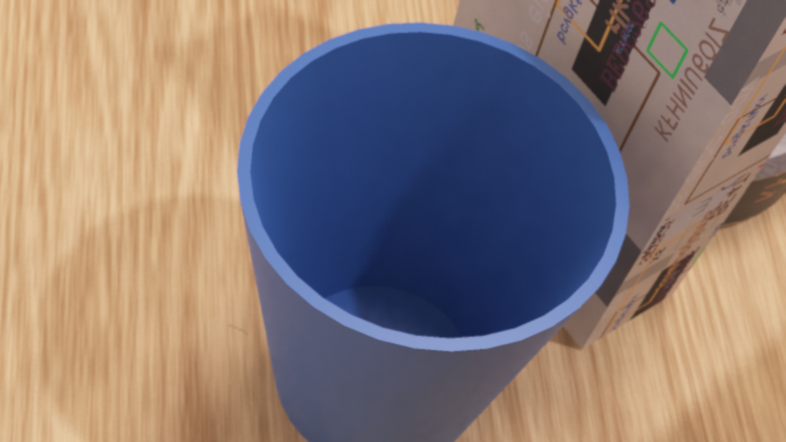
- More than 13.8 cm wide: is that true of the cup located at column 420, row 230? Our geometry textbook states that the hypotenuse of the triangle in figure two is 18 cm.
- No
